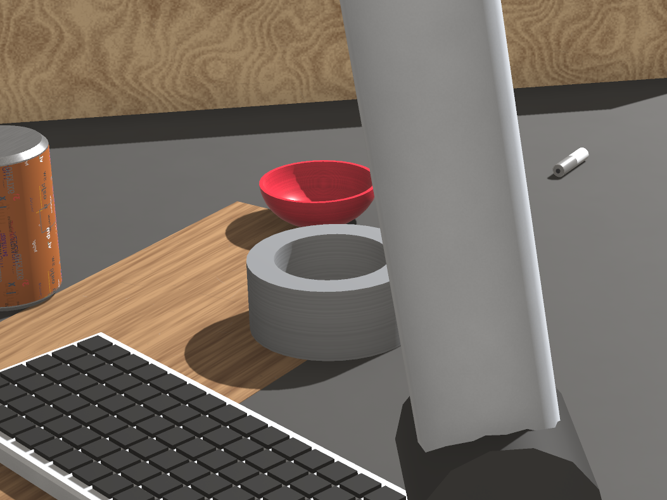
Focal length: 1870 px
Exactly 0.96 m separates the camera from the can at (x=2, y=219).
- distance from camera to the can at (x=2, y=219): 0.96 m
